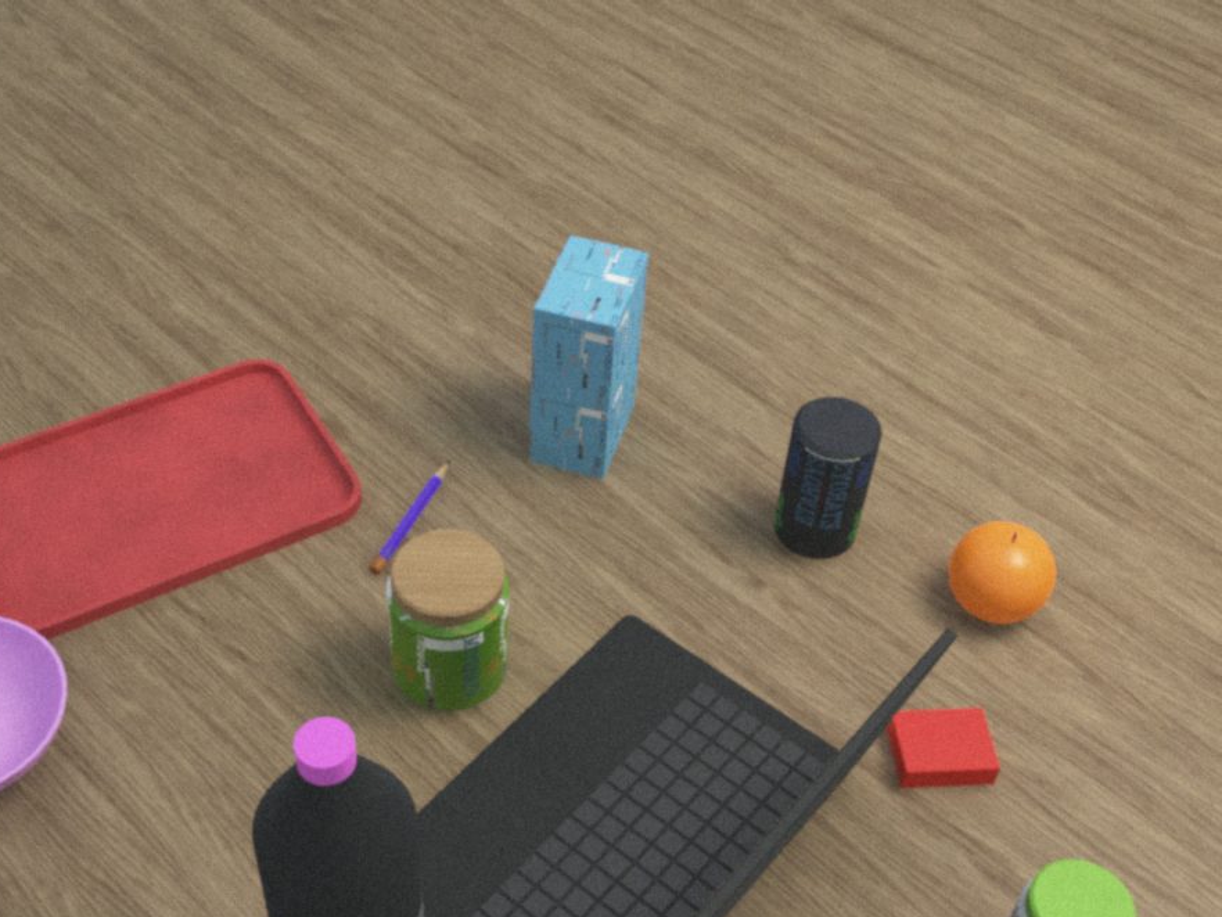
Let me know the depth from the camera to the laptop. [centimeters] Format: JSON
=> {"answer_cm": 113}
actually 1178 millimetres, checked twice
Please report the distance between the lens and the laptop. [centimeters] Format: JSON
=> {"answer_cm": 117.8}
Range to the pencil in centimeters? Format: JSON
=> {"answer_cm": 137.4}
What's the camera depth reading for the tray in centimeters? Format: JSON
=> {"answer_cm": 139.8}
